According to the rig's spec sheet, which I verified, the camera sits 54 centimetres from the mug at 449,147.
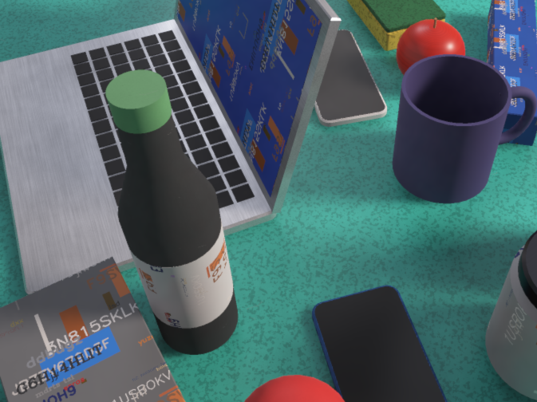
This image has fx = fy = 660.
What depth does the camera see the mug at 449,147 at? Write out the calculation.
Depth ≈ 54.0 cm, as given
Answer: 54.0 cm
